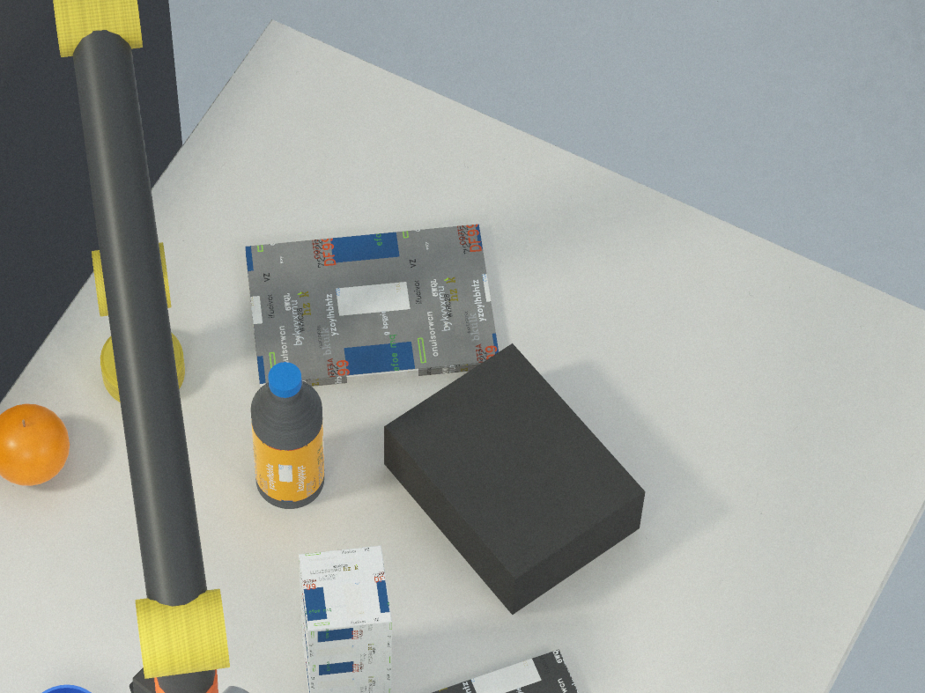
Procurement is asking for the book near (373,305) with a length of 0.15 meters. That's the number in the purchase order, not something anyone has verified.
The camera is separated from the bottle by 2.8 meters.
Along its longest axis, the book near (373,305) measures 0.23 meters.
